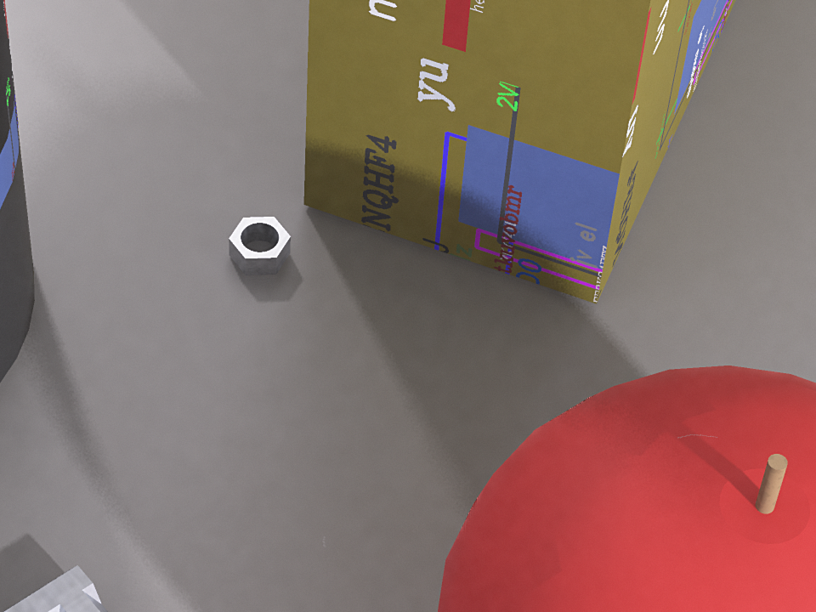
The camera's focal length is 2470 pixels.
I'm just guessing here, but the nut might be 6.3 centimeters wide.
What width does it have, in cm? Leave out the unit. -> 1.1
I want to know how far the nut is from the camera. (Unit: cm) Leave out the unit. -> 45
